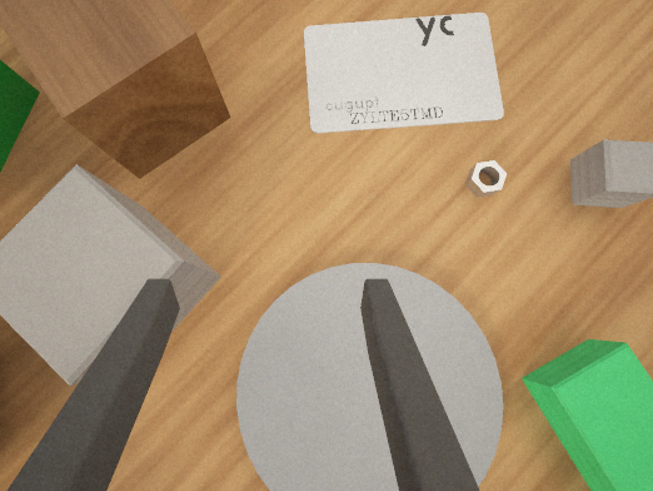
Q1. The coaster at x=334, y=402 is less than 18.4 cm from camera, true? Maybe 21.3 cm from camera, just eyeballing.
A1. Yes.

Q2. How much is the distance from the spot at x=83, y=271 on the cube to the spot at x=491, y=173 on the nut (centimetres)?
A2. 15.8 cm.

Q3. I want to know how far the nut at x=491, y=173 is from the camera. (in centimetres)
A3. 15.8 cm.

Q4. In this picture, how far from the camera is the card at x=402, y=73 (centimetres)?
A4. 16.7 cm.

